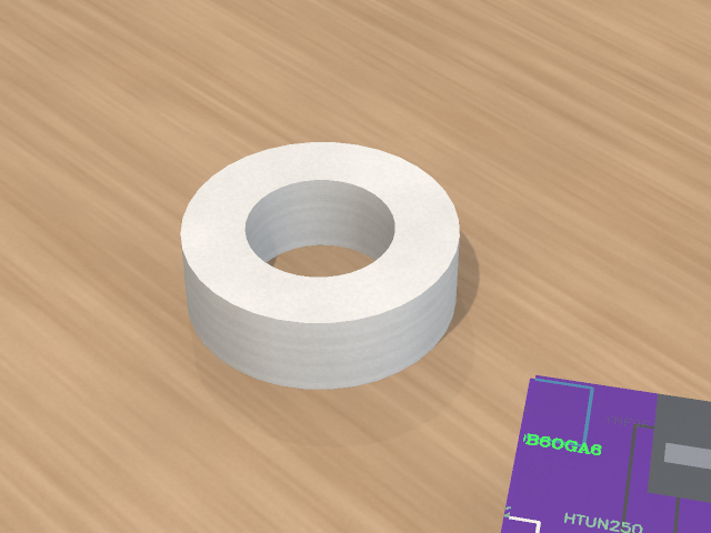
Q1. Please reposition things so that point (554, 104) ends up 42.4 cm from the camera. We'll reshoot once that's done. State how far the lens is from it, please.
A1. The z-distance from the camera to point (554, 104) is 41.4 cm.

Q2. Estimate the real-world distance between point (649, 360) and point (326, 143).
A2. The vector from point (649, 360) to point (326, 143) has a length of 8.7 cm.

